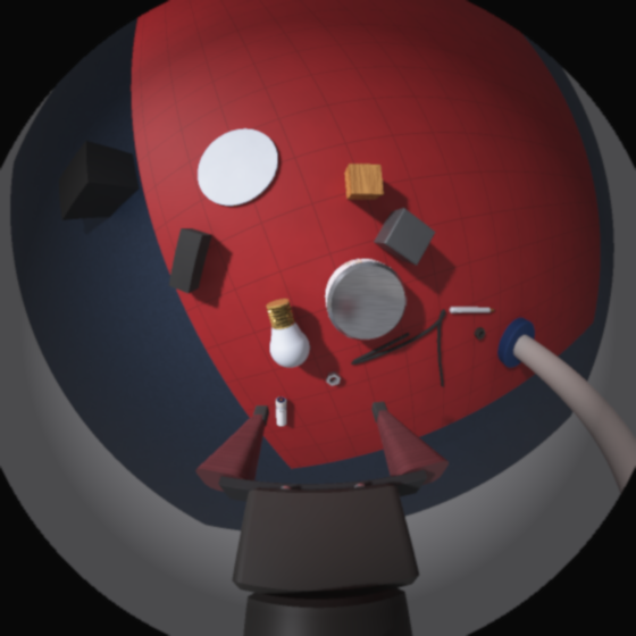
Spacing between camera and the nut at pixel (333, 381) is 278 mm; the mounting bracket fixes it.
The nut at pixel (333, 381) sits 278 mm from the camera.
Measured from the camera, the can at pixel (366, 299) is 207 mm away.
